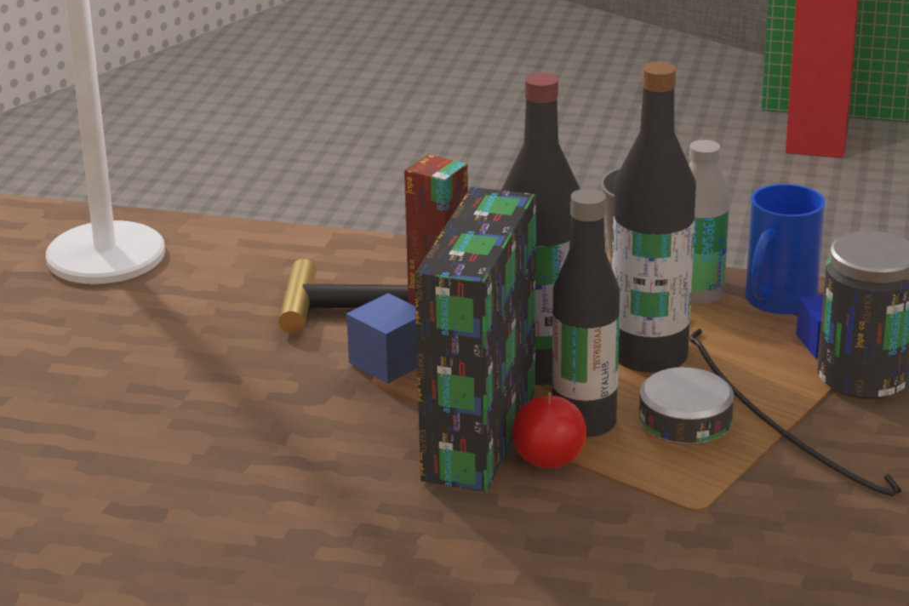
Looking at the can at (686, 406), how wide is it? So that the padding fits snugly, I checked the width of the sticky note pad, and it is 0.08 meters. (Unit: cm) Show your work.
Depth ≈ 171.4 cm
Edge pixels: (639, 406), (733, 406)
Size in pixels = 733 − 639 = 94 px
Focal length ≈ 1890 px
Actual size = depth × size in pixels / focal length = 171.4 × 94 / 1890 = 8.5 cm
